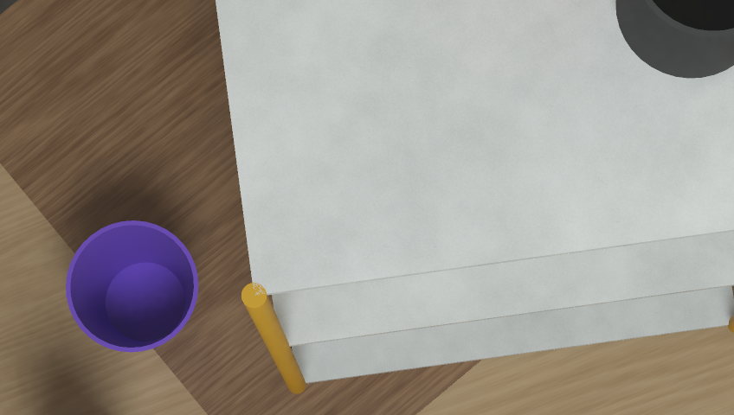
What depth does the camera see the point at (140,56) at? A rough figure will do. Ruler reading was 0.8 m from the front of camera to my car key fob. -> It's roughly 1.8 m from the lens.
